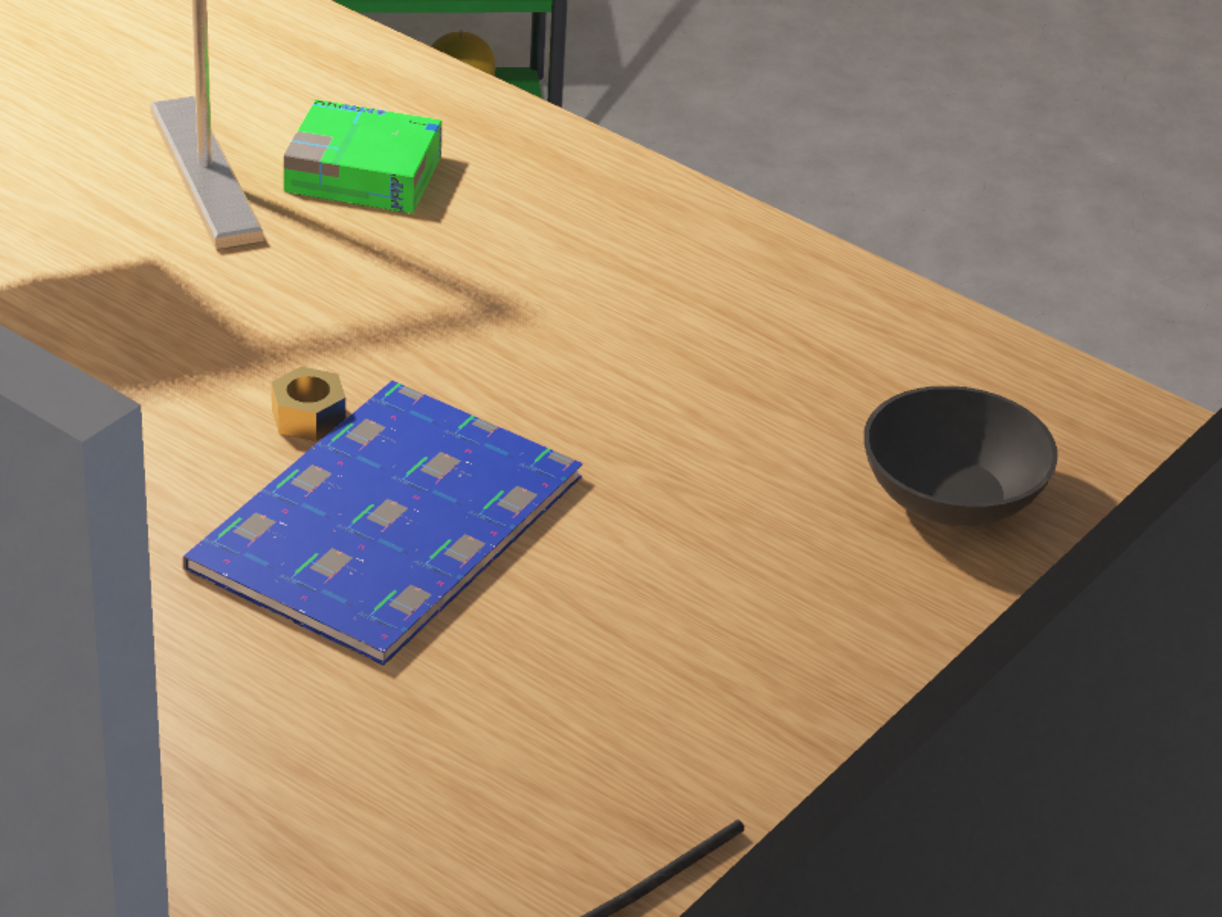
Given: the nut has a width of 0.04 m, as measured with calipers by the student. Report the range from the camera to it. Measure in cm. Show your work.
Actual size ≈ 4.0 cm (as stated)
Edges: (272, 404), (344, 404)
Size in pixels = 344 - 272 = 72 px
Focal length ≈ 2990 px
Depth = focal length * actual size / size in pixels = 2990 * 4.0 / 72 = 166.1 cm
